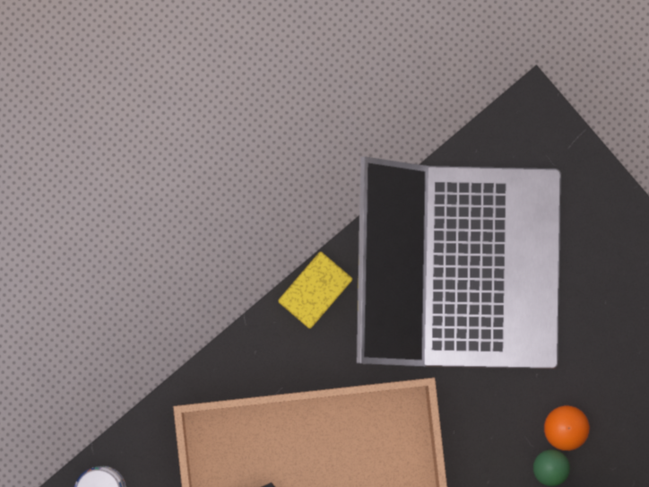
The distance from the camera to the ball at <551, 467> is 488 centimeters.
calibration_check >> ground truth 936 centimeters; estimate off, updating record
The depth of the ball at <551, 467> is 936 centimeters.
